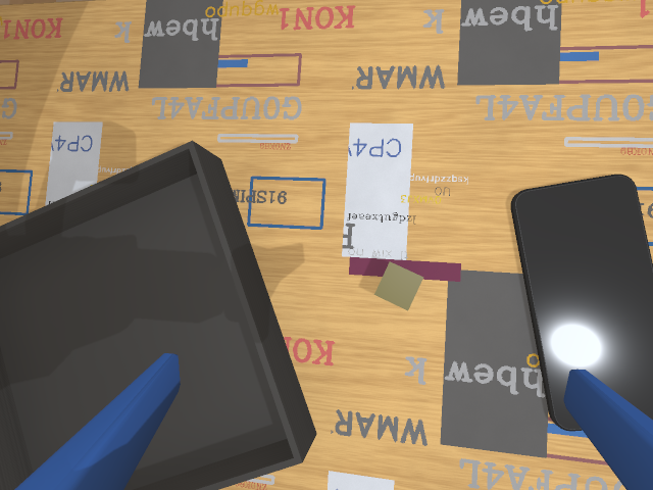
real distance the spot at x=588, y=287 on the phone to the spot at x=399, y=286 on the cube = 12.1 cm
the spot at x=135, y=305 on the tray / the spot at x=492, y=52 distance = 32.7 cm
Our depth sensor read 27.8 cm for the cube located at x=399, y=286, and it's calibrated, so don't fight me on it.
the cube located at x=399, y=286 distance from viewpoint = 27.8 cm
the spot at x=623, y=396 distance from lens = 26.6 cm
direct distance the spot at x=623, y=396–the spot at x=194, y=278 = 30.3 cm
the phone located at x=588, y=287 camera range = 27.4 cm
